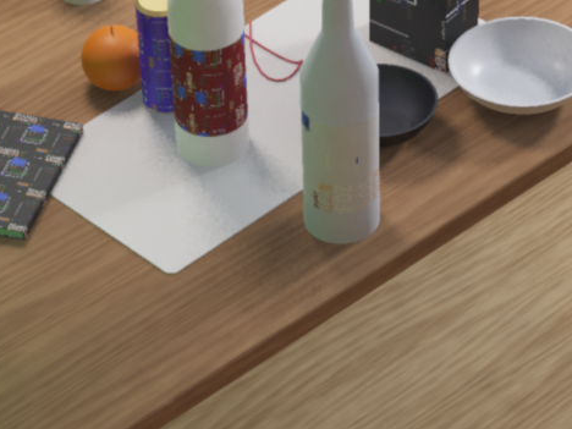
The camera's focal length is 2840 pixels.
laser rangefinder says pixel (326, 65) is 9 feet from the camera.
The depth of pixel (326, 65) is 9 feet.
